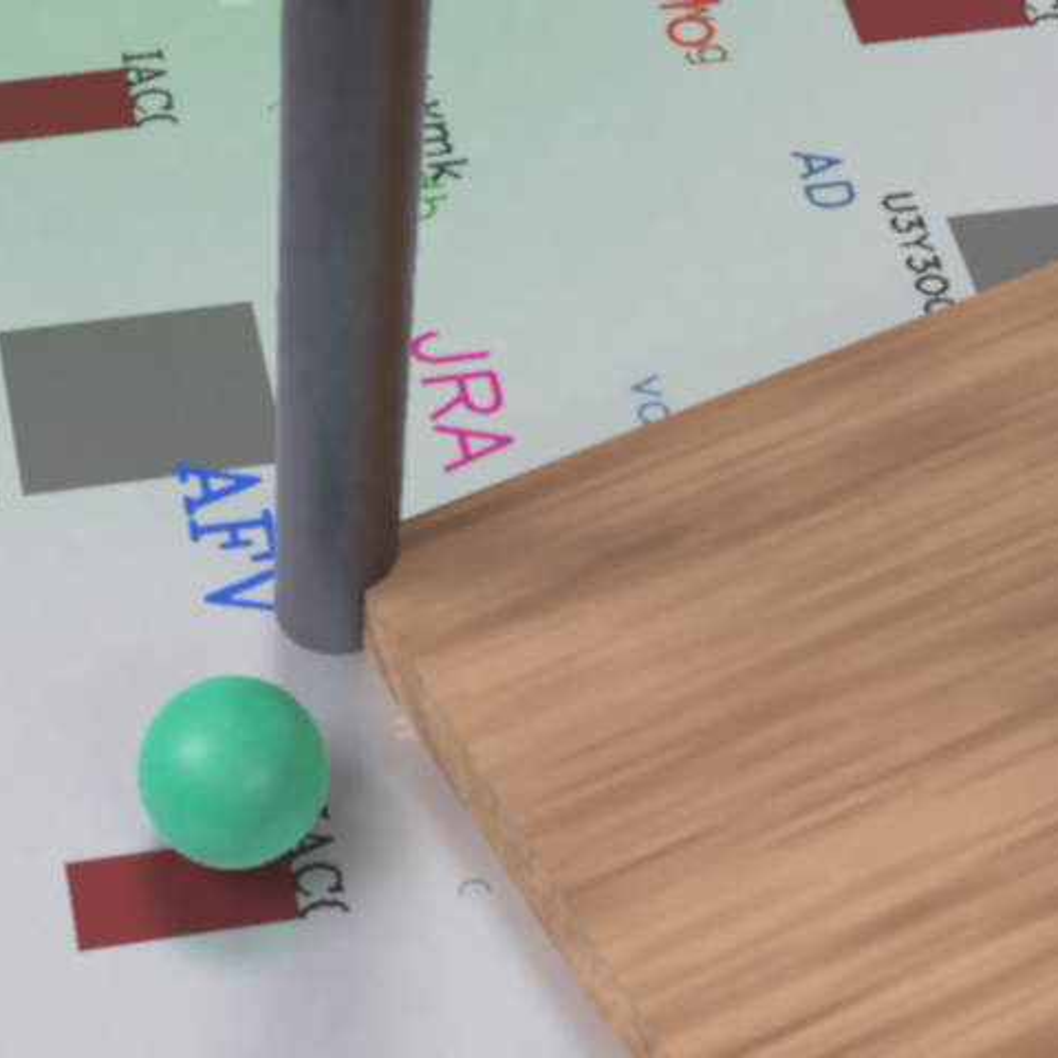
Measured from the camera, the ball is 49.2 cm away.
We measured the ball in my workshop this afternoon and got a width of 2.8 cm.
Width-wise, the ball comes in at 2.8 cm.
